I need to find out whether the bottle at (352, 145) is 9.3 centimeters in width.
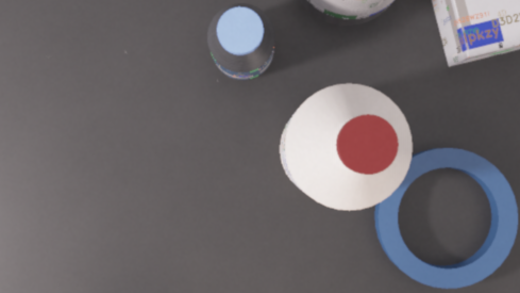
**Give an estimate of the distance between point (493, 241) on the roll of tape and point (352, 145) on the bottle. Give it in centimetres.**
Approx. 31.3 centimeters.

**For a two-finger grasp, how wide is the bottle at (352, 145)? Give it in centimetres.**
Approx. 7.4 centimeters.

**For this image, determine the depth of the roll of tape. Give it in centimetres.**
Approx. 80.7 centimeters.

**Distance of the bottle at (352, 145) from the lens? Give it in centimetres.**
Approx. 53.3 centimeters.

